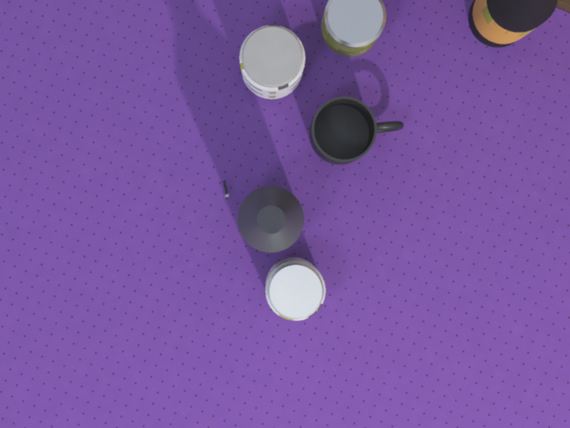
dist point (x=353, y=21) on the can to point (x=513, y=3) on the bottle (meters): 0.2
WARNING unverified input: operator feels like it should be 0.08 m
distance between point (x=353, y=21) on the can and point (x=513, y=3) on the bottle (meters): 0.2
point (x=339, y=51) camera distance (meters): 1.76
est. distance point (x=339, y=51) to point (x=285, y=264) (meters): 0.29
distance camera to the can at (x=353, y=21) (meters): 1.68
